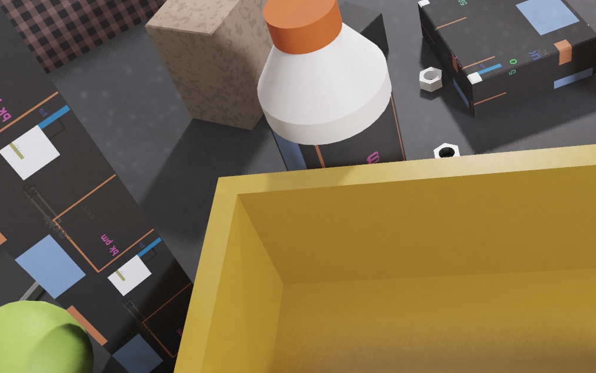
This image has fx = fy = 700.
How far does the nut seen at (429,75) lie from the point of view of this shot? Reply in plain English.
41.6 centimetres or so.
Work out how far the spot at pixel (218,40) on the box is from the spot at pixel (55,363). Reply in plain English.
That's roughly 18.5 centimetres.
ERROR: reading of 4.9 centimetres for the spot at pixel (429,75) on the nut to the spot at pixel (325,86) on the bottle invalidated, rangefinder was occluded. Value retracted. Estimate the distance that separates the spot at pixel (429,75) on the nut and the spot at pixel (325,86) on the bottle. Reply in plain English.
Estimated: 14.9 centimetres.
